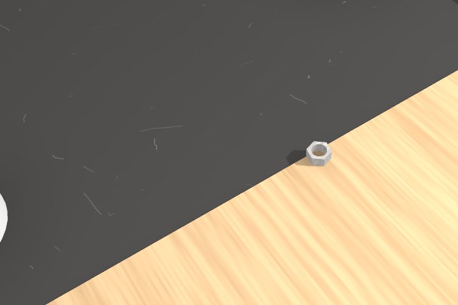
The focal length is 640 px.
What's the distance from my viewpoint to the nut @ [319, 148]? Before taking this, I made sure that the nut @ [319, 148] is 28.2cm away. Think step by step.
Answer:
Distance from the camera ≈ 28.2 cm (from the question)
Answer: 28.2 cm
